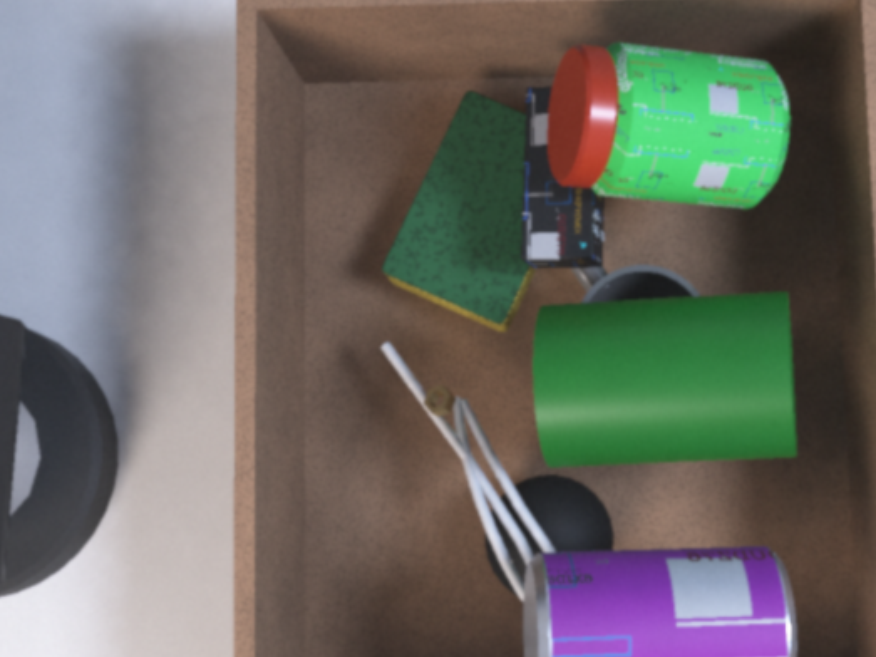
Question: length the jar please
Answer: 4.3 in

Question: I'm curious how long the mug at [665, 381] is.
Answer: 4.3 in

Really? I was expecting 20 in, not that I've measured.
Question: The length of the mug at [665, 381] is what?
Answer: 4.3 in

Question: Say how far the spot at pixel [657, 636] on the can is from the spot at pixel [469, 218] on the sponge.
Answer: 10 in

